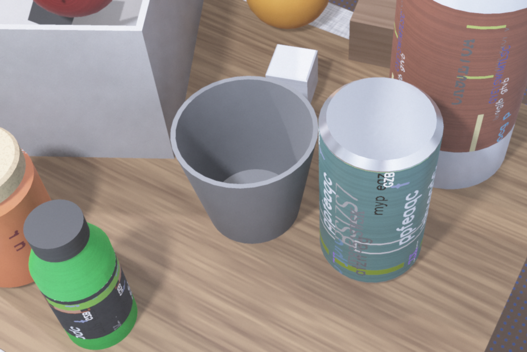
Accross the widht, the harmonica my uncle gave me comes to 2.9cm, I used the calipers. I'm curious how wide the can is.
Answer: 6.3cm
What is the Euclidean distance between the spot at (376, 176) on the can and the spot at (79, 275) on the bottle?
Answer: 16.2cm
